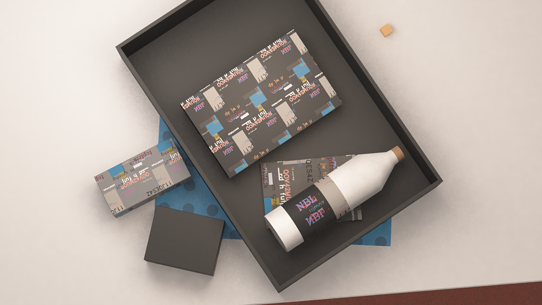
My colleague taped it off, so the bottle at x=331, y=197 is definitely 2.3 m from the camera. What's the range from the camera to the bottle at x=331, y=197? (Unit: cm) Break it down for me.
Depth ≈ 230.0 cm (given)
Answer: 230.0 cm
